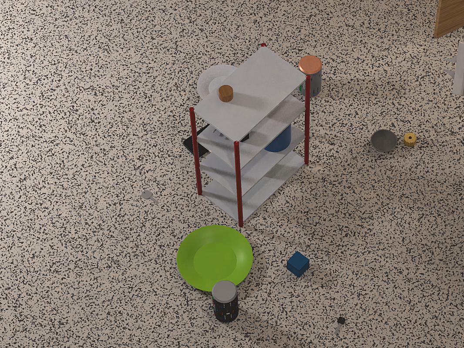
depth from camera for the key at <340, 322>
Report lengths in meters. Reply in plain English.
3.91 m or so.
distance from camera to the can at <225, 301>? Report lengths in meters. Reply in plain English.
Its depth is about 3.81 m.
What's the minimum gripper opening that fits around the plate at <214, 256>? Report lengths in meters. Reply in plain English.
Around 0.2 m, I'd say.
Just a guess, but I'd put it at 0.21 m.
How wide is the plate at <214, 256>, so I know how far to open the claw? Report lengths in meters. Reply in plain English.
I'd estimate 0.2 m.
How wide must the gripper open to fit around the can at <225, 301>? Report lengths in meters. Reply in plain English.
Around 0.06 m across.
